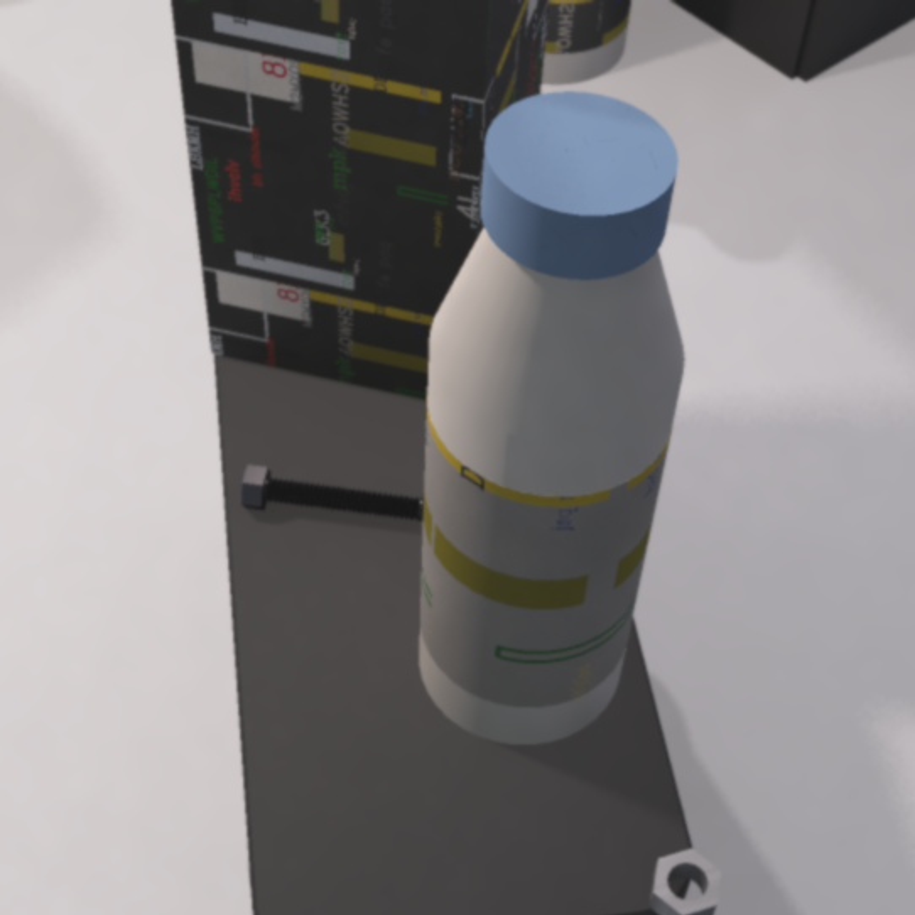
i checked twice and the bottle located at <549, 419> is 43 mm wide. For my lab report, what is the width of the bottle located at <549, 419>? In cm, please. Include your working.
Real size = 4.3 cm (as stated)
So the width is 4.3 cm.
